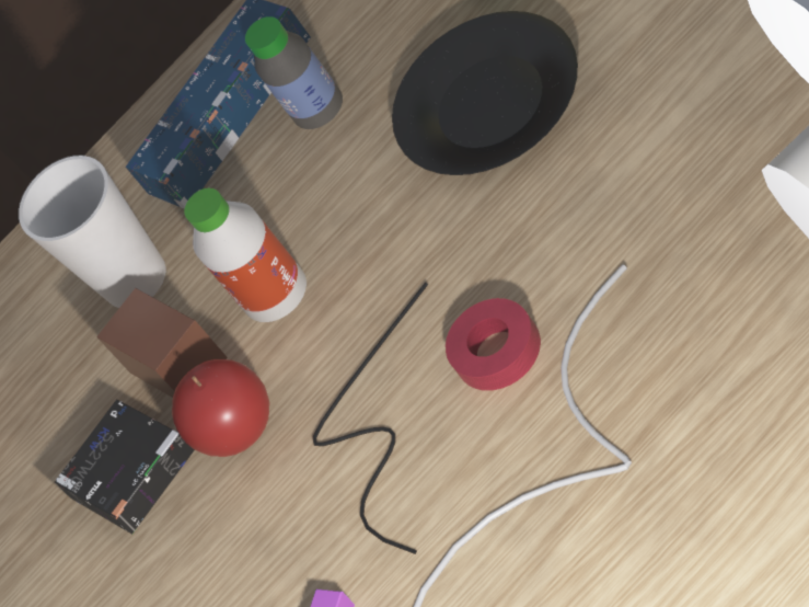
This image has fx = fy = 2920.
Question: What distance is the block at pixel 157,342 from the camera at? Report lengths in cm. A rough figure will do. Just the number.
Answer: 215

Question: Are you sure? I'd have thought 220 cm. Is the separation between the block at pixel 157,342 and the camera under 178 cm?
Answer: No.

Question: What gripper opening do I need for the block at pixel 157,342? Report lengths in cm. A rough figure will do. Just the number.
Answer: 7

